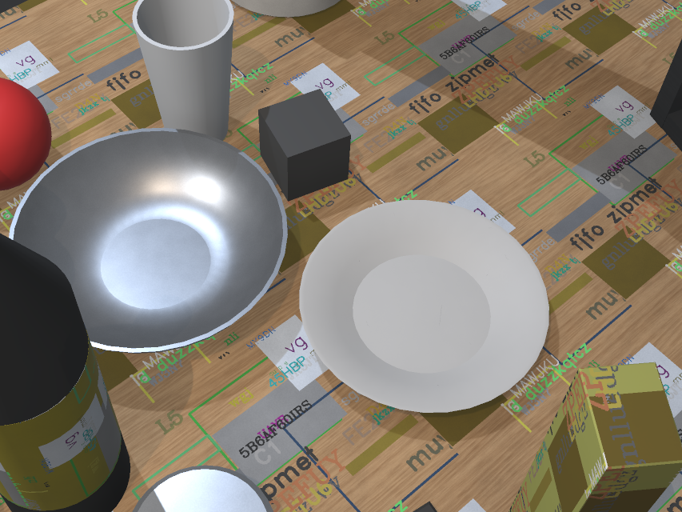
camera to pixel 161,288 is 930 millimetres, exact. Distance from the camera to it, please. 930 millimetres
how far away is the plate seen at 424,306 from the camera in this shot Roughly 929 millimetres
